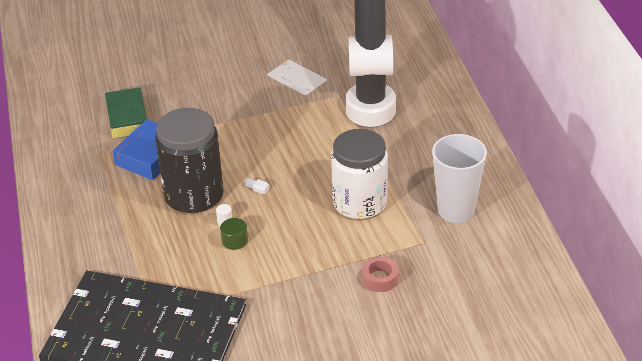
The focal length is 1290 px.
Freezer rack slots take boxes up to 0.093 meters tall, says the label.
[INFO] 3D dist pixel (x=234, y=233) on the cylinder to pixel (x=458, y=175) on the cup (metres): 0.32
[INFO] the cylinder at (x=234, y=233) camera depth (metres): 1.78
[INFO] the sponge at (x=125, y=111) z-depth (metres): 1.99
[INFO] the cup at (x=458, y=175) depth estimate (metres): 1.75
